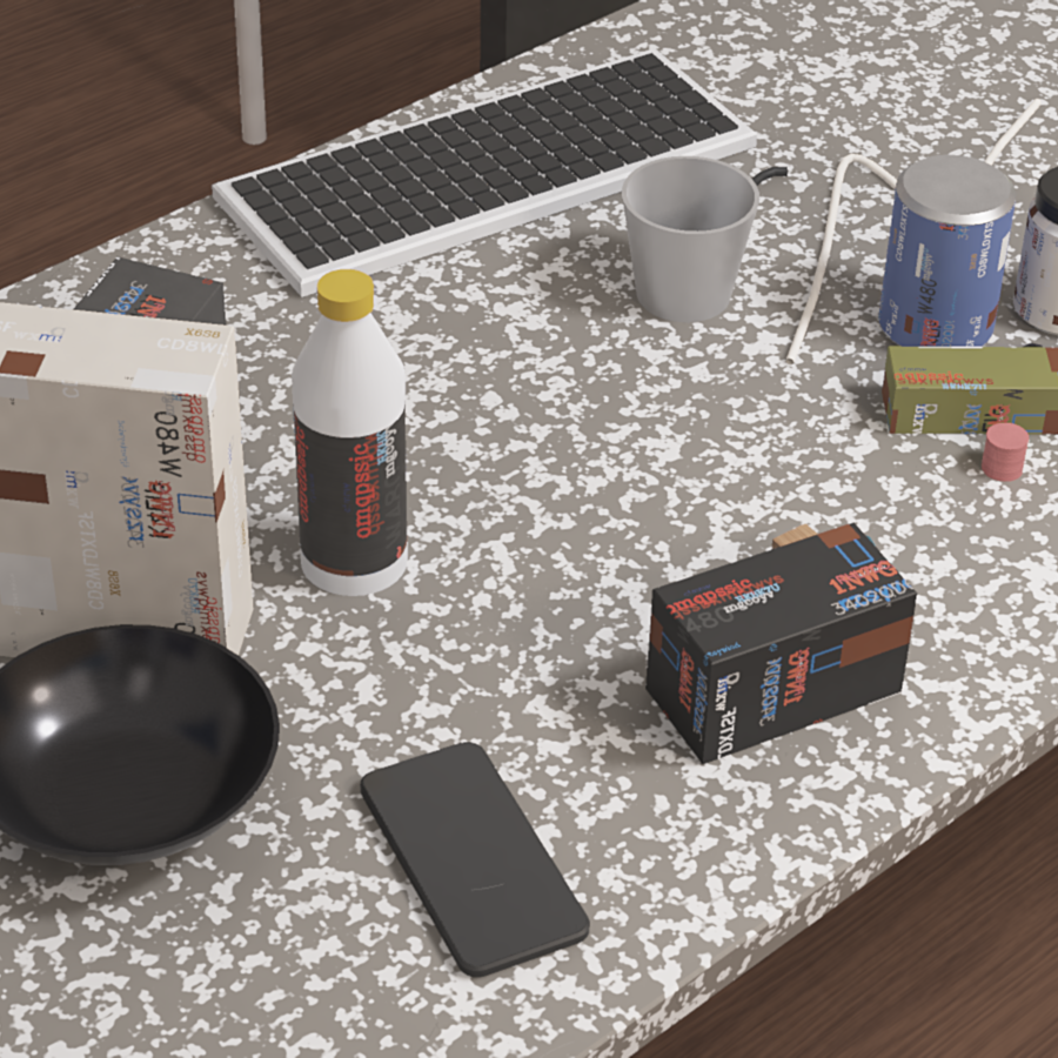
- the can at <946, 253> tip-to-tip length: 0.12 meters
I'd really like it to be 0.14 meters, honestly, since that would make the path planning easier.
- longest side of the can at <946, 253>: 0.12 meters
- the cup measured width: 0.08 meters
